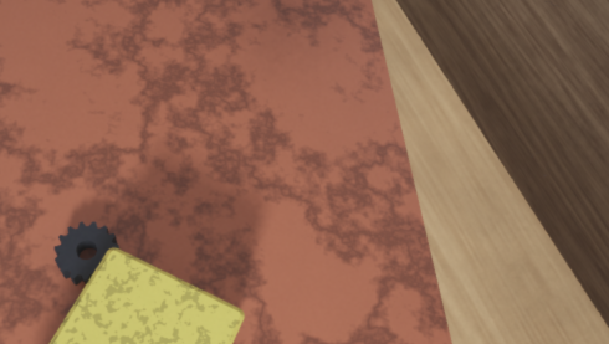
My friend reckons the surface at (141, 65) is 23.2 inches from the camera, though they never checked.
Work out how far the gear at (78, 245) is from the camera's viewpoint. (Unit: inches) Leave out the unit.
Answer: 9.1
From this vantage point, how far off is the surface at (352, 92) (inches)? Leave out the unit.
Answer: 12.9
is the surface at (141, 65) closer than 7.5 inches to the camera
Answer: No.
